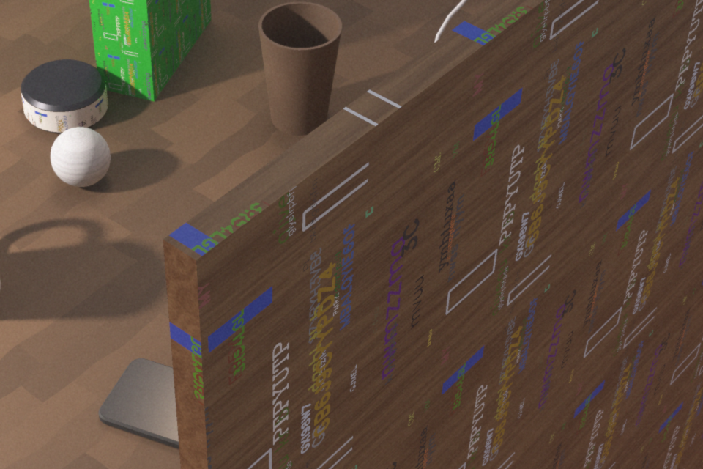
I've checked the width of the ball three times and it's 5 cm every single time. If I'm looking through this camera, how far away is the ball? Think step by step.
True span = 5.0 cm, as given
Endpoints: (50, 156), (110, 156)
Apparent span = 110 - 50 = 60 px
Focal length ~ 1460 px
Depth = focal length * true span / apparent span = 1460 * 5.0 / 60 = 121.7 cm
